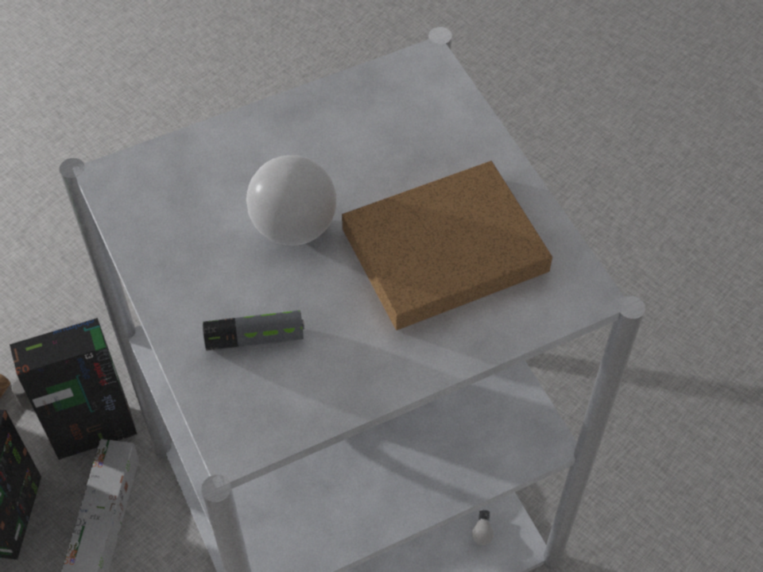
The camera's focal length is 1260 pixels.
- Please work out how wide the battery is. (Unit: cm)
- About 2 cm
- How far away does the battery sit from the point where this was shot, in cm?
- About 88.8 cm
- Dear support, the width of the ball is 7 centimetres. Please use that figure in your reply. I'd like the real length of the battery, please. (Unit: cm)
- About 7.5 cm
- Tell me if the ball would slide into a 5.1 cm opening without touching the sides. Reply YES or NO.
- NO
